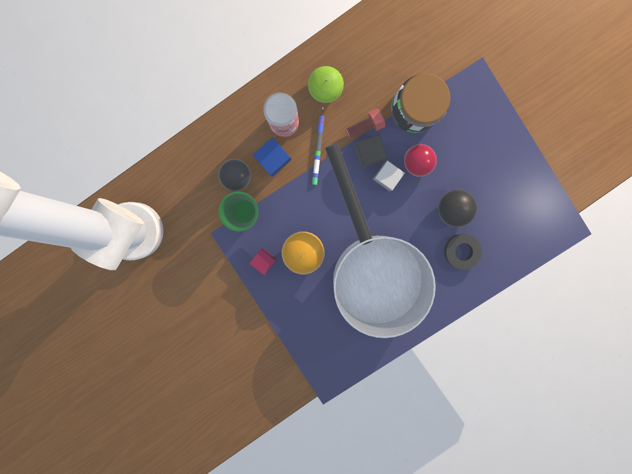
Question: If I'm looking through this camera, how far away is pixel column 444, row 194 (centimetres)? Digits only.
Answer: 99.8

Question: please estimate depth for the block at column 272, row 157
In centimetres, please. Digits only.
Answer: 94.7

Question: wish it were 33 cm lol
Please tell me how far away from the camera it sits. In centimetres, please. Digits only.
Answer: 94.7

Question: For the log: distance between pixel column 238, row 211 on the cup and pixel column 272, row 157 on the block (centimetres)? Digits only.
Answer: 12.2

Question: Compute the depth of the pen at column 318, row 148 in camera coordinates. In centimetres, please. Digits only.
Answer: 98.2

